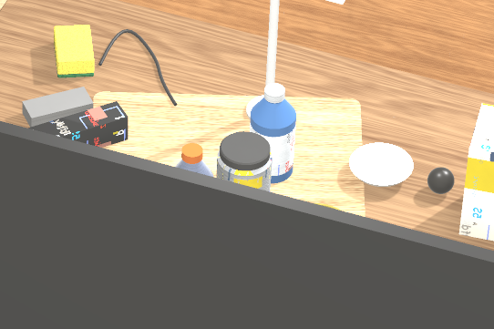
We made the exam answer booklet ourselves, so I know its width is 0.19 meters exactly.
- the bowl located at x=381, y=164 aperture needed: 0.09 meters.
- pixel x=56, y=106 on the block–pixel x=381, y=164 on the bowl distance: 0.5 meters.
